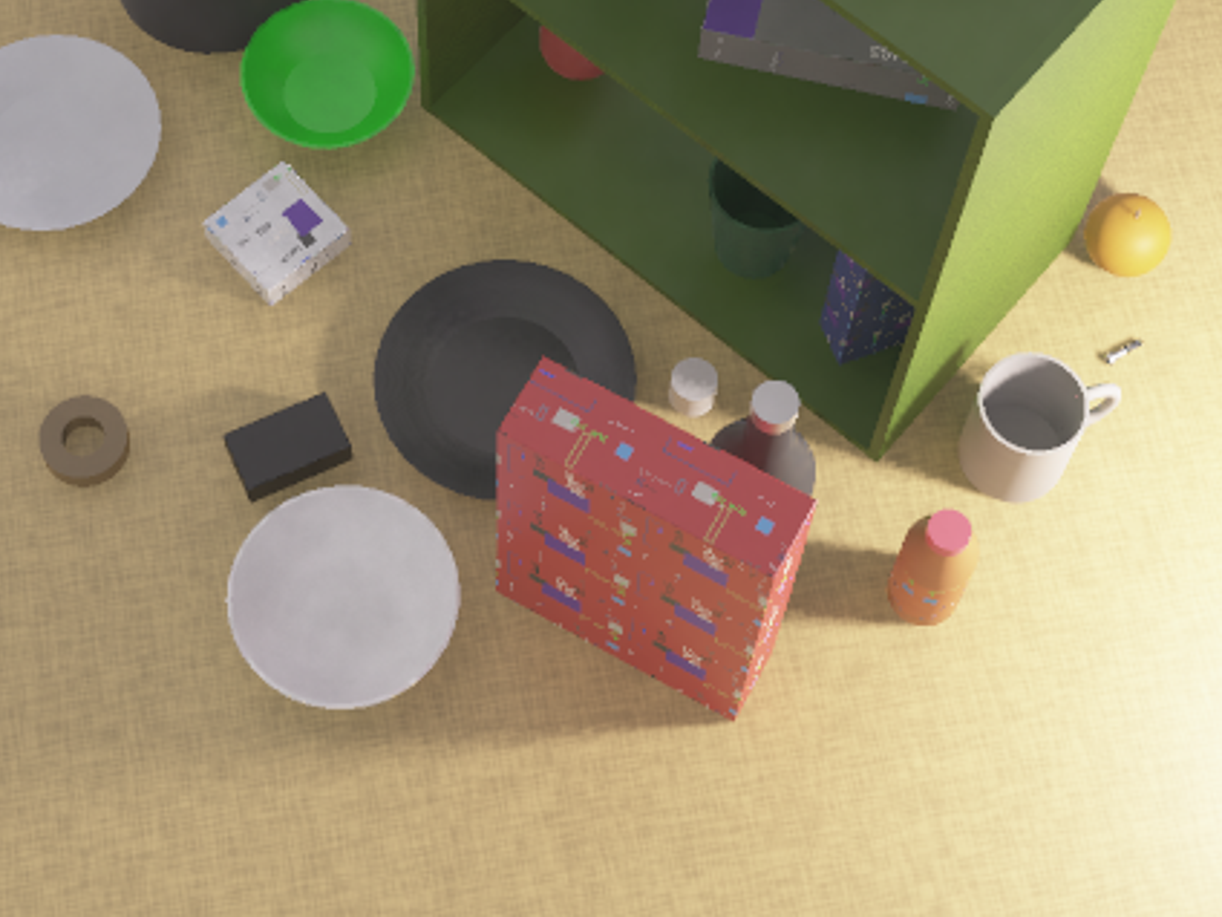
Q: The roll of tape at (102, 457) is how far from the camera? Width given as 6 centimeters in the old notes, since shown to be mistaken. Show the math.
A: Real size ≈ 6.6 cm
Edge pixels: (38, 441), (128, 441)
Size in pixels = 128 − 38 = 90 px
Focal length ≈ 2690 px
Depth = focal length × real size ÷ size in pixels = 2690 × 6.6 ÷ 90 = 197.3 cm
